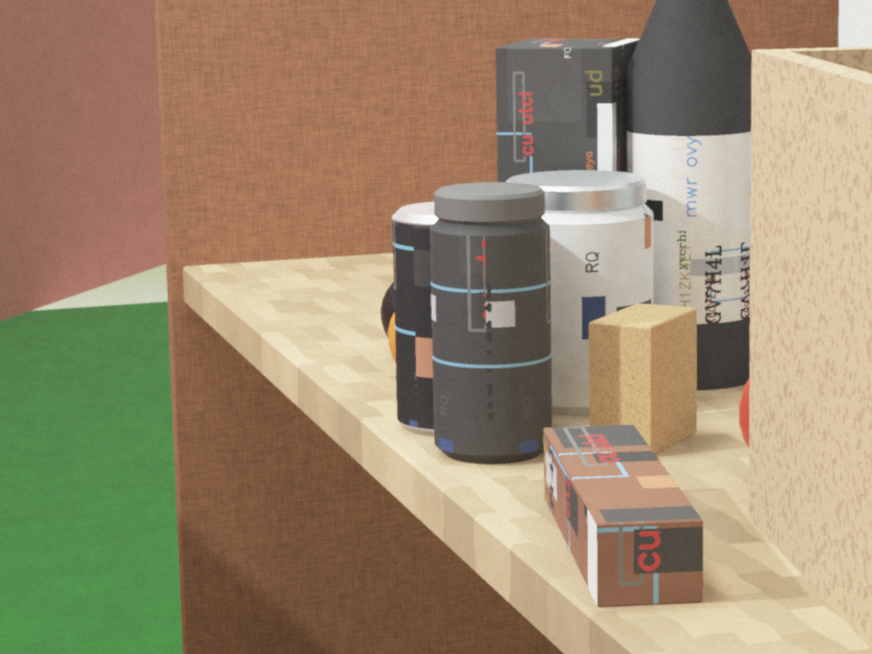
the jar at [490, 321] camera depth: 1.229 m
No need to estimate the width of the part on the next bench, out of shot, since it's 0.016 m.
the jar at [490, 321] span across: 0.061 m
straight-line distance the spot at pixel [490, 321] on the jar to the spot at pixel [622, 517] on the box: 0.245 m
